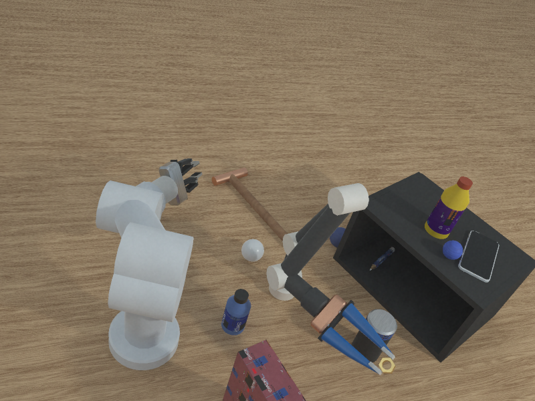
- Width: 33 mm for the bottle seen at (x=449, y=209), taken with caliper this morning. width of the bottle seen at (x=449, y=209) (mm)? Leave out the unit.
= 33
